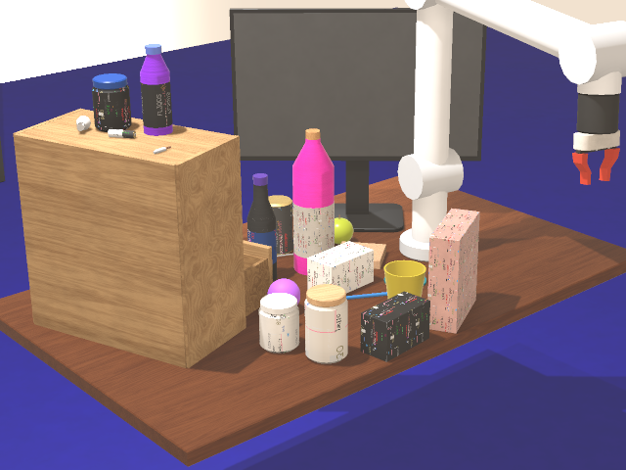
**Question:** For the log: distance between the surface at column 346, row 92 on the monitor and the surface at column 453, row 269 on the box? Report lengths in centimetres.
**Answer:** approx. 66 cm

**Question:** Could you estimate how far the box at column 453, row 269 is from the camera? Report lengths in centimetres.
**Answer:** approx. 228 cm

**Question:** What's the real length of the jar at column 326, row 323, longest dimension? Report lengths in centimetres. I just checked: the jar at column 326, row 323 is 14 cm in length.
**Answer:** 14 cm

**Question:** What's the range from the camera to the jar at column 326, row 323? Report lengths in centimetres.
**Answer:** approx. 210 cm

